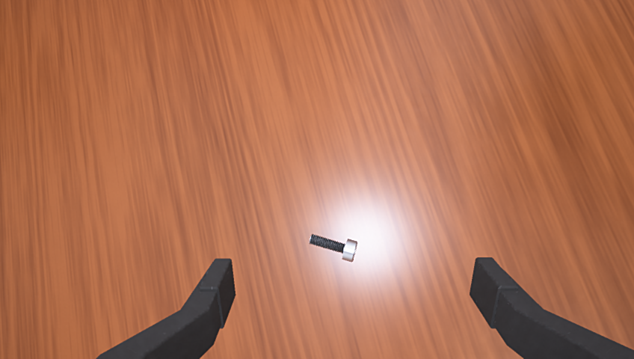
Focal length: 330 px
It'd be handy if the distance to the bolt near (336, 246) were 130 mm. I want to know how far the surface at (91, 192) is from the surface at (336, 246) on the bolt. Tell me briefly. 165 mm
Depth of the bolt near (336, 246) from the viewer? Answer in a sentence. I'd say 174 mm.
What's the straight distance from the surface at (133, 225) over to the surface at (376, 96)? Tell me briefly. approx 169 mm
